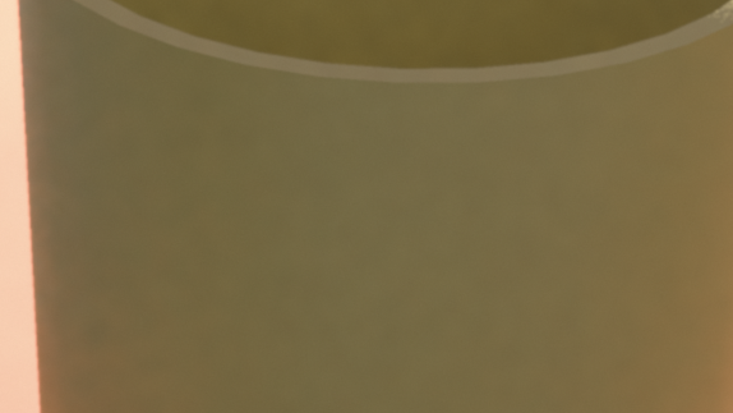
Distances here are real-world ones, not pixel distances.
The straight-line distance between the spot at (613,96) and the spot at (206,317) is 0.05 metres.
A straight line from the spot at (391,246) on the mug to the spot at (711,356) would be 0.05 metres long.
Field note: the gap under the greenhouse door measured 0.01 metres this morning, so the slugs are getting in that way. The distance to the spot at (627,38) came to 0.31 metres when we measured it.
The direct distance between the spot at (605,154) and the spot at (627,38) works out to 0.07 metres.
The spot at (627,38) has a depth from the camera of 0.31 metres.
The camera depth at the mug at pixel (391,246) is 0.24 metres.
